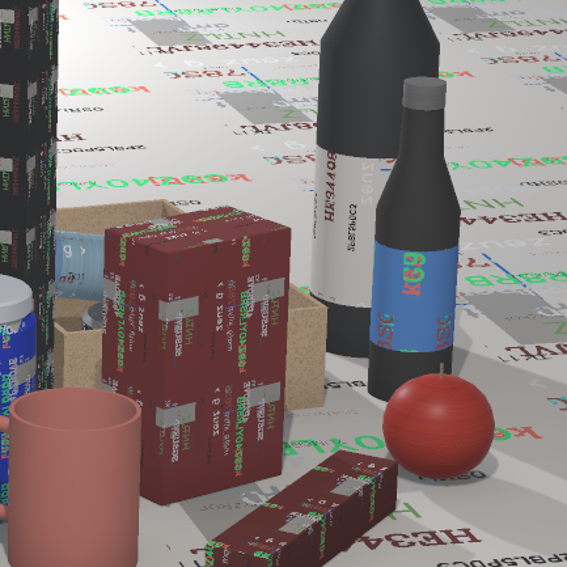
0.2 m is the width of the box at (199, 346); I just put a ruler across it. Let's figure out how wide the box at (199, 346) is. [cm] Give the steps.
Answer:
Physical span ≈ 20.0 cm (given)
No estimate is needed, so the answer is 20.0 cm.
